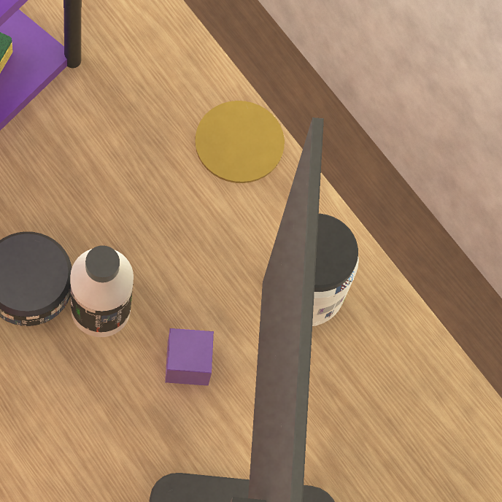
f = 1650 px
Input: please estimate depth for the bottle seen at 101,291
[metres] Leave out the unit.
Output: 1.46
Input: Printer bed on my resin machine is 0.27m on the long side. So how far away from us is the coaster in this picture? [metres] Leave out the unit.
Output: 1.62
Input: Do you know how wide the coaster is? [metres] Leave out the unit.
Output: 0.09
